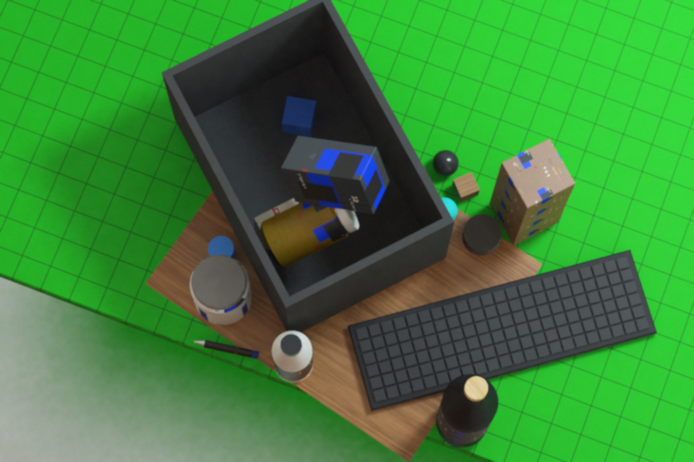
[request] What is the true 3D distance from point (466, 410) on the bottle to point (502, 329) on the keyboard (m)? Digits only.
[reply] 0.3
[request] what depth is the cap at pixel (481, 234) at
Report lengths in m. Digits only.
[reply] 2.8
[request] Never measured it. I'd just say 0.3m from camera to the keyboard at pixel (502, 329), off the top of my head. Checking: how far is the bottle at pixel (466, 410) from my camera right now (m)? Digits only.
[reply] 2.5
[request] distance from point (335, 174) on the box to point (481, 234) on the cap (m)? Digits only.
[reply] 0.3
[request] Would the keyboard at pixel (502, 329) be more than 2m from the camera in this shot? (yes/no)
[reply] Yes.
